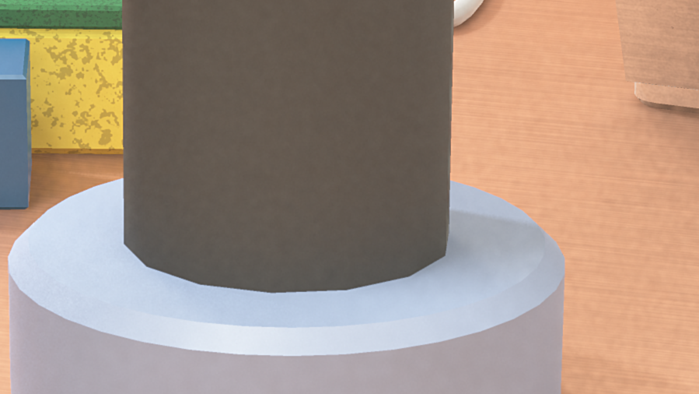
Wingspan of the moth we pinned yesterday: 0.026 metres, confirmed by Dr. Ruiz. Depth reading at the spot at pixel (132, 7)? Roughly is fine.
0.67 metres

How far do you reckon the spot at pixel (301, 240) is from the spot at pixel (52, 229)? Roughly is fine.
0.06 metres

